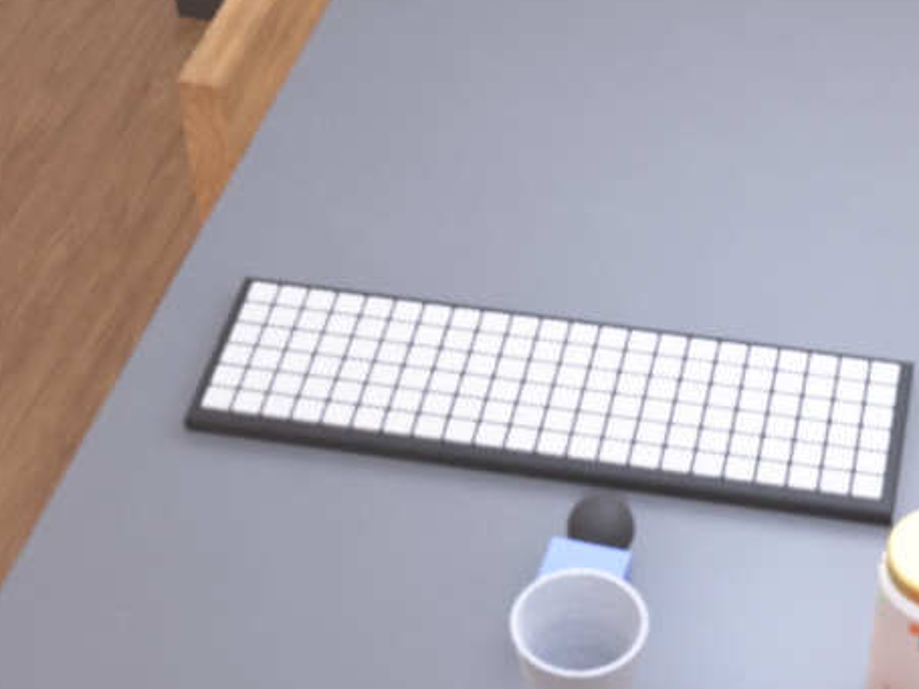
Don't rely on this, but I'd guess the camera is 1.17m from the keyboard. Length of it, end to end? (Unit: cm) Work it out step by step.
Distance ~ 146.5 cm
Edge pixels: (214, 350), (902, 445)
Span in pixels = sqrt((902 - 214)**2 + (445 - 350)**2) = 695 px
Focal length ~ 2390 px
Physical span = distance * span in pixels / focal length = 146.5 * 695 / 2390 = 42.6 cm
